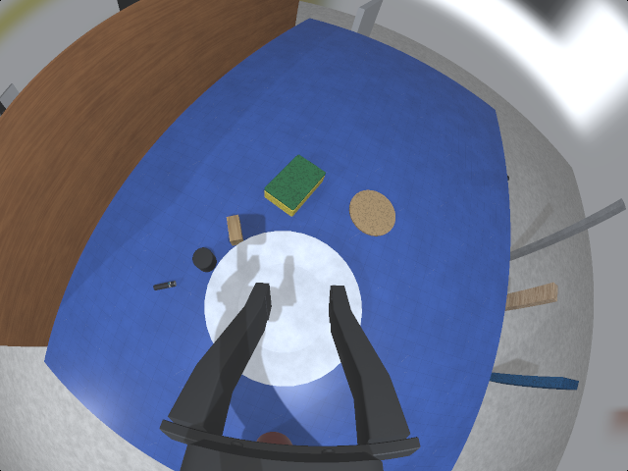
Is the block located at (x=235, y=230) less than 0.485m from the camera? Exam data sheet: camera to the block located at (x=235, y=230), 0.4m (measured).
yes
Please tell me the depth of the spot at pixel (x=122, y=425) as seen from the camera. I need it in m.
0.257
